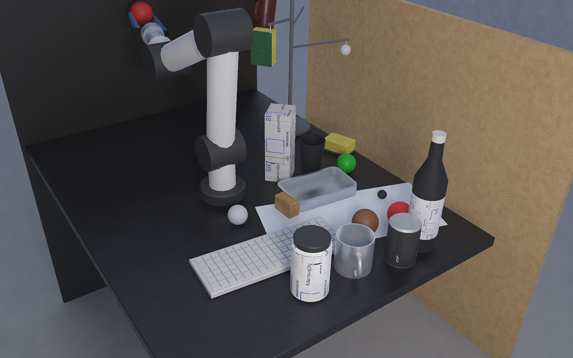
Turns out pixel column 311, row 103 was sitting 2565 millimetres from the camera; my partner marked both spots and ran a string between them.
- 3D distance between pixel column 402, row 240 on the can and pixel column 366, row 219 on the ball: 144 millimetres
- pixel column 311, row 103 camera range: 2565 millimetres
